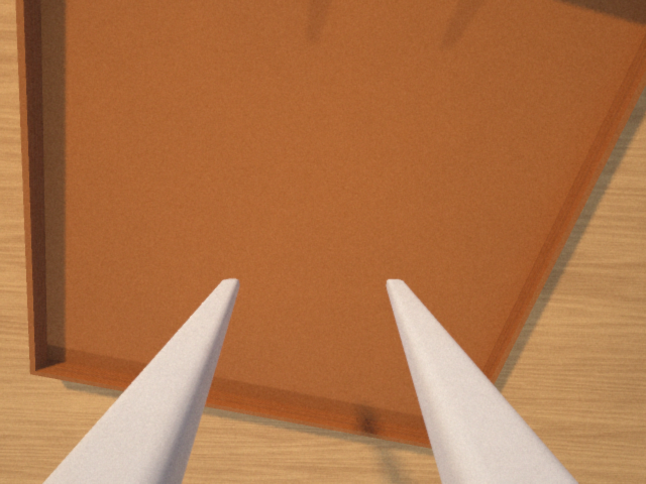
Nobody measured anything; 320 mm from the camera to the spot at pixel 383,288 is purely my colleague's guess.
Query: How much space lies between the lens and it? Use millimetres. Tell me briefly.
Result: 253 mm.
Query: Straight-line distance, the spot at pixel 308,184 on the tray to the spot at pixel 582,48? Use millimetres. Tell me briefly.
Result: Estimated: 149 mm.
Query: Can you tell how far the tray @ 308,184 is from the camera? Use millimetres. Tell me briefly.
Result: I'd say 228 mm.
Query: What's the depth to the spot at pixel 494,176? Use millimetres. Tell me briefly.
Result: 226 mm or so.
